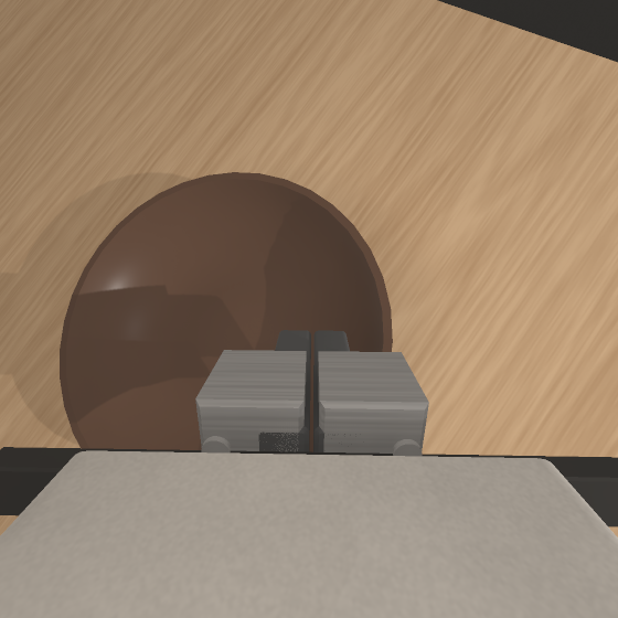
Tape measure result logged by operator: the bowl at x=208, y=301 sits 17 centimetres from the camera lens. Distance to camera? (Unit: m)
According to the information above, 0.17 meters.
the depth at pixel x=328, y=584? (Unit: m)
Depth: 0.038 meters.
